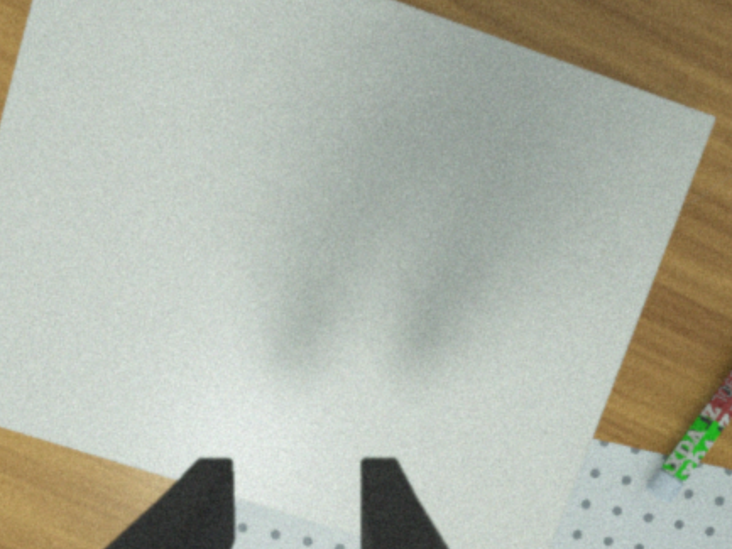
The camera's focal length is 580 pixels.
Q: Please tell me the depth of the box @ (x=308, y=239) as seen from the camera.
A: 0.178 meters
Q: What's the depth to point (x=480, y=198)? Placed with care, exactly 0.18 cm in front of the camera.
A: About 0.181 meters, going by the photo. Is 0.18 cm a typo?
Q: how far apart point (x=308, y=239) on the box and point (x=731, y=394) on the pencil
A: 0.153 meters
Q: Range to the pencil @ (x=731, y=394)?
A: 0.201 meters
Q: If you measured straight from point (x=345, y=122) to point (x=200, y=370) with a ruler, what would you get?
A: 0.087 meters
